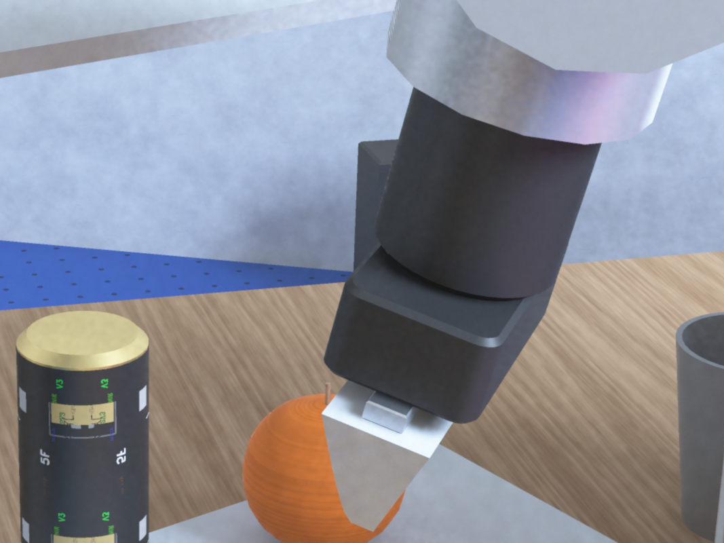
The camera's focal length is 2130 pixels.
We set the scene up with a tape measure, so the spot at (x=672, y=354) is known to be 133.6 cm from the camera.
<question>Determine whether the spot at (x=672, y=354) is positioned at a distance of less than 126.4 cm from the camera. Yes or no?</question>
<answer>no</answer>
